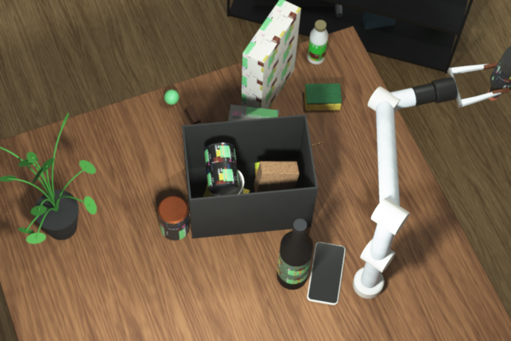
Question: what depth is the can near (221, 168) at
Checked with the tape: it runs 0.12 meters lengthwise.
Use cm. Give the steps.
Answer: Physical size = 12.0 cm (as stated)
Edge pixels: (218, 142), (224, 194)
Apparent size = sqrt((224 - 218)^2 + (194 - 142)^2) = 52 px
Focal length: about 1010 px
Depth = focal length * physical size / apparent size = 1010 * 12.0 / 52 = 233.1 cm
